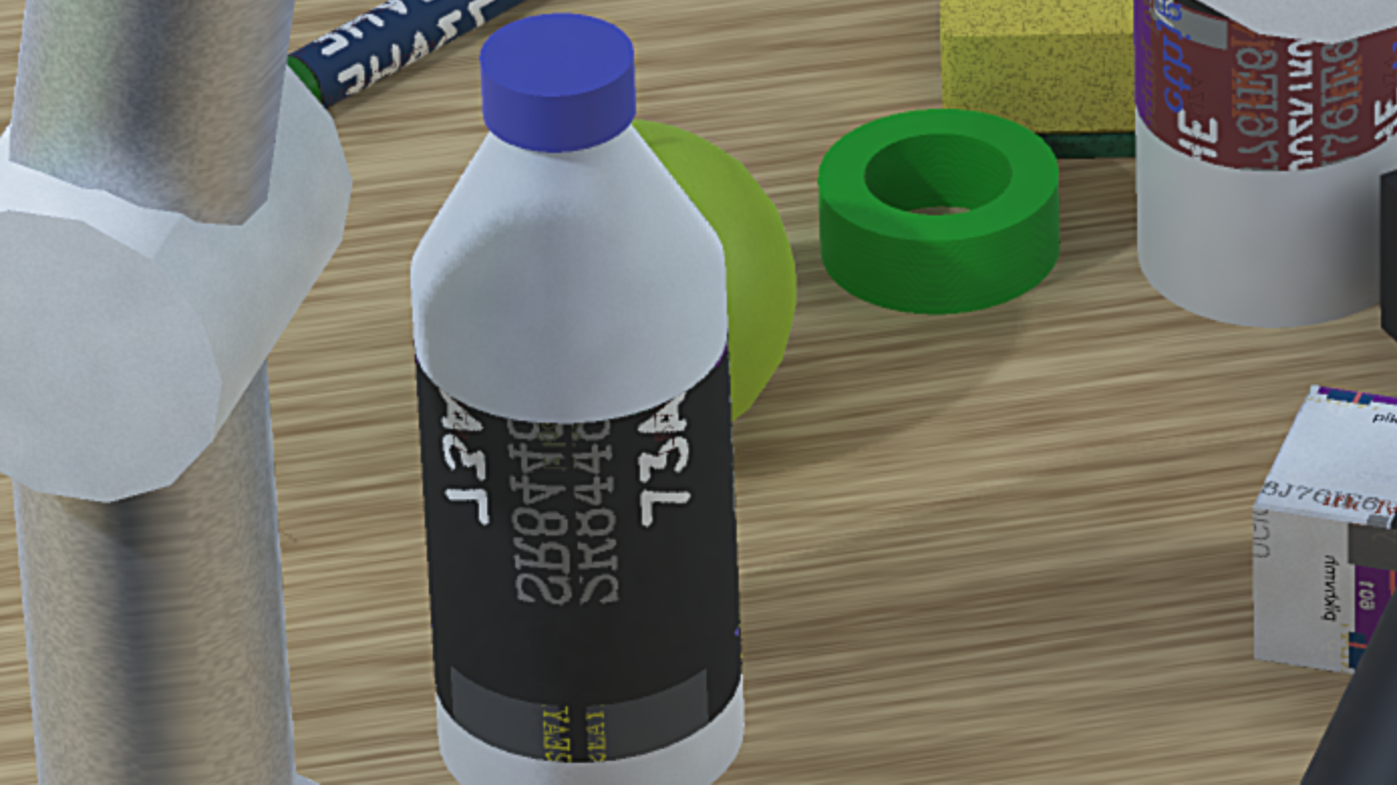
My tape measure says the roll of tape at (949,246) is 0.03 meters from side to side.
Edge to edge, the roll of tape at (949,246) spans 0.03 meters.
